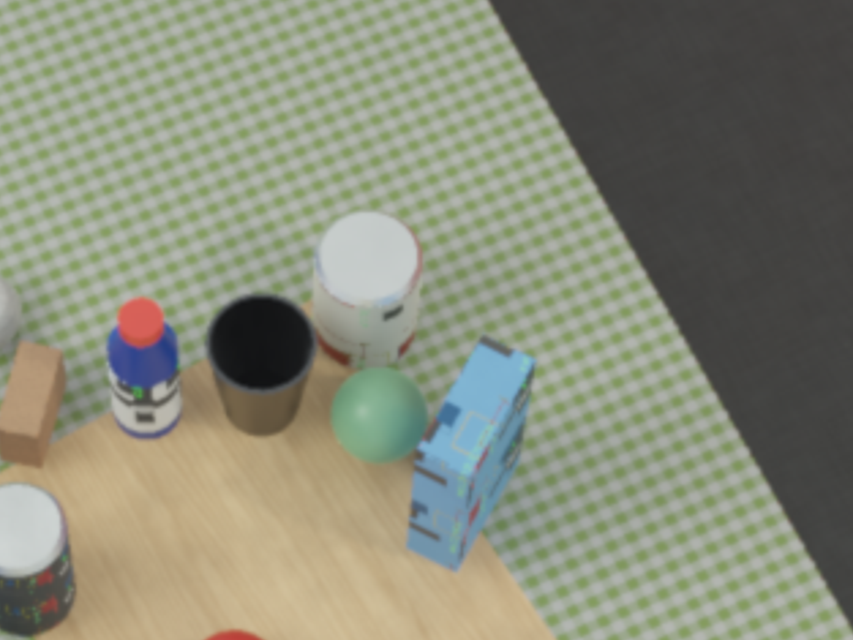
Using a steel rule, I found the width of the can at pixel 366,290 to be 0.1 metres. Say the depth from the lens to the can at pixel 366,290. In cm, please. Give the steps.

Physical span = 10.0 cm (your figure)
Opposite edges: (315, 287), (419, 292)
Span in pixels = √((419 − 315)² + (292 − 287)²) = 104 px
Focal length ≈ 3380 px
Distance = focal length × physical span ÷ span in pixels = 3380 × 10.0 ÷ 104 = 325.0 cm
